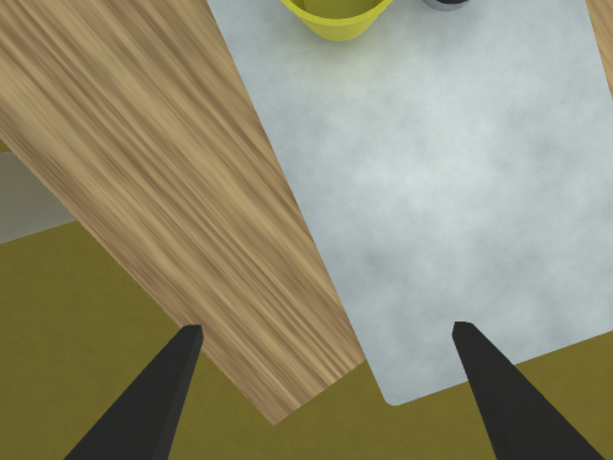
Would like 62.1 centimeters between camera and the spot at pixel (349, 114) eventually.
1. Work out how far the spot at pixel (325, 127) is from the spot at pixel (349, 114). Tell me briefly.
Somewhere around 1.9 centimeters.
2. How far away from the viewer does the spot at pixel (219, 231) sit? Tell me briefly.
That's 30.6 centimeters.
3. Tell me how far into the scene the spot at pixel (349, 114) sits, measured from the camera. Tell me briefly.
Roughly 27.7 centimeters from the viewpoint.
